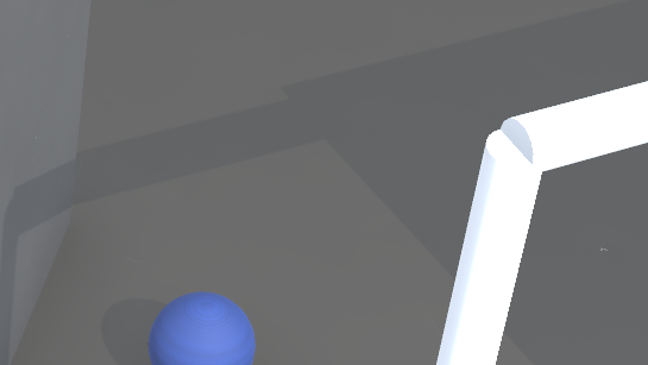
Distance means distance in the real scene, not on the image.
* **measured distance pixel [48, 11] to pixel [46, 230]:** 12.7 centimetres
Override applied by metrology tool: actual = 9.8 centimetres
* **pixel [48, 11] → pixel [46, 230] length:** 9.8 centimetres
